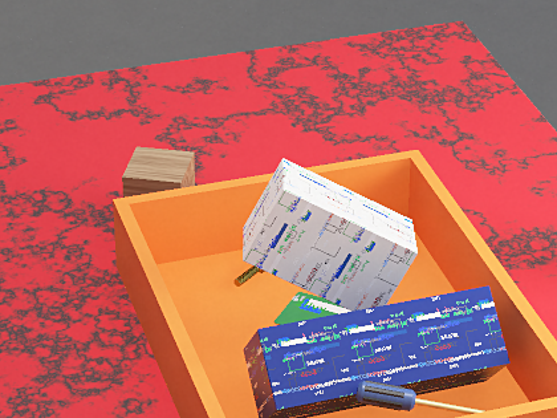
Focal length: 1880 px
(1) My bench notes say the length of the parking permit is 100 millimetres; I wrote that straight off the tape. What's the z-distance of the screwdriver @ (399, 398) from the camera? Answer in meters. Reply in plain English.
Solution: The distance between the lens and the screwdriver @ (399, 398) is 1.51 m.
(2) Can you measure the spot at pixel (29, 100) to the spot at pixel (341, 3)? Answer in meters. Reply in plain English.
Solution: As the crow flies, the spot at pixel (29, 100) to the spot at pixel (341, 3) is 2.23 m.
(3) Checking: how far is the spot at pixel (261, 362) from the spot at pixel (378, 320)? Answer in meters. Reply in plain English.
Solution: The direct distance between the spot at pixel (261, 362) and the spot at pixel (378, 320) works out to 0.1 m.
